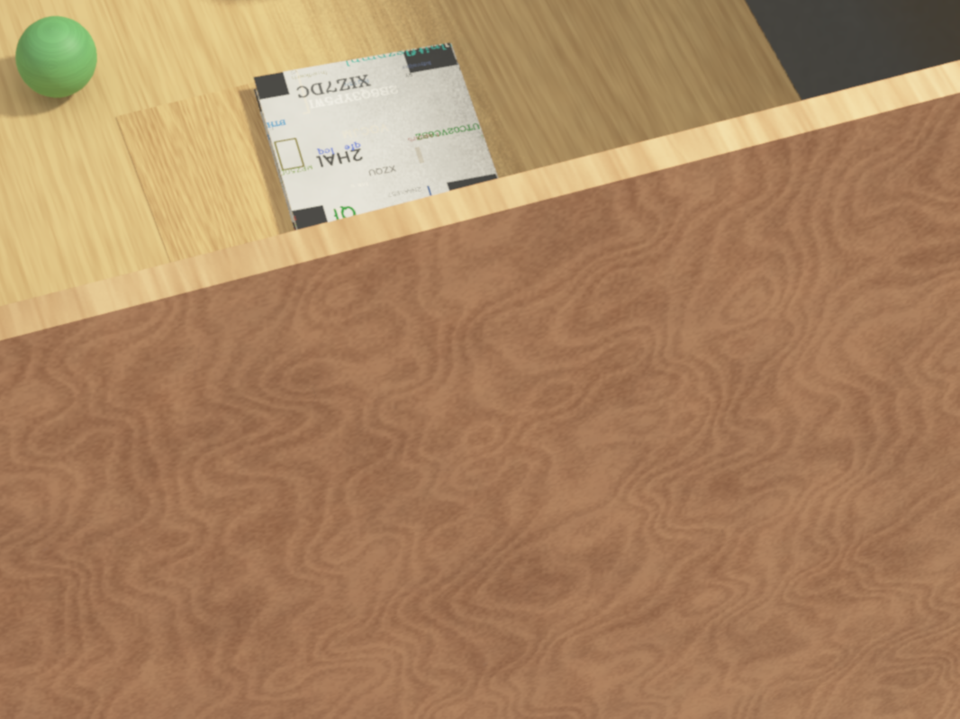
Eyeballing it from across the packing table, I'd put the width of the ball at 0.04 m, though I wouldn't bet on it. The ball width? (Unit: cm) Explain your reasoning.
Depth ≈ 217.8 cm
Endpoints: (20, 74), (92, 38)
Span in pixels = √((92 − 20)² + (74 − 38)²) = 80 px
Focal length ≈ 2850 px
Real span = depth × span in pixels ÷ focal length = 217.8 × 80 ÷ 2850 = 6.1 cm
